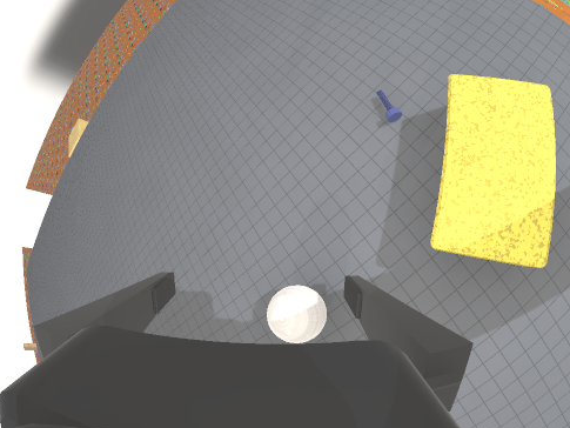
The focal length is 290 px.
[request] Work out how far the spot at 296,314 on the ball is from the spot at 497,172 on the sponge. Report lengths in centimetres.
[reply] 13.9
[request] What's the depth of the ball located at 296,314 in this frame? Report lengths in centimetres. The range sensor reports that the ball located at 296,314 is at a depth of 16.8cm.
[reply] 16.8
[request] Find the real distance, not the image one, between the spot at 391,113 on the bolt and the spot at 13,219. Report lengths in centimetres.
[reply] 163
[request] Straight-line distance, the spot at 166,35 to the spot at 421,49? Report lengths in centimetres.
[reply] 41.6
